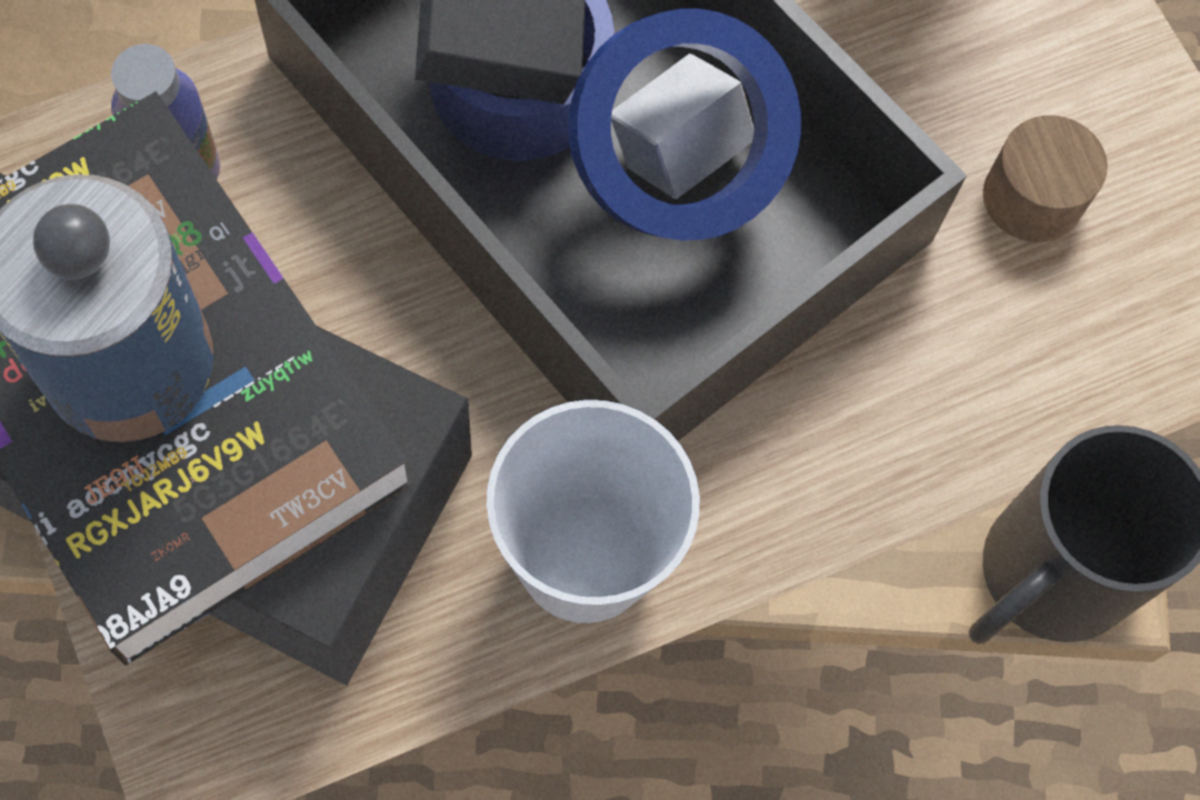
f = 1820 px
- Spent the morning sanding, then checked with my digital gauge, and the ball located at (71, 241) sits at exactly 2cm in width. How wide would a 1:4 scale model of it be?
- 0.5cm
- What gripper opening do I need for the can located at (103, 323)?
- 5.3cm
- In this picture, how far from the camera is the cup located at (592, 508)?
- 65.3cm
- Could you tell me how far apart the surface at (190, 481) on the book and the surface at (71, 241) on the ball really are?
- 10.9cm
